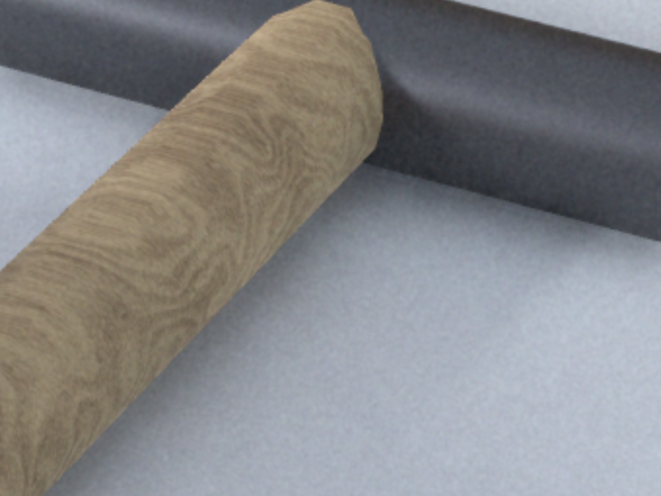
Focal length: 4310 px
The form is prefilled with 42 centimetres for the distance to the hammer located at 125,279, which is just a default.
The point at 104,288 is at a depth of 56 centimetres.
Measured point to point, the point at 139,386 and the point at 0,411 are 4 centimetres apart.
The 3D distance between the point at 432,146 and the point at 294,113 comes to 3 centimetres.
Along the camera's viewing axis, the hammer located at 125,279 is 56 centimetres out.
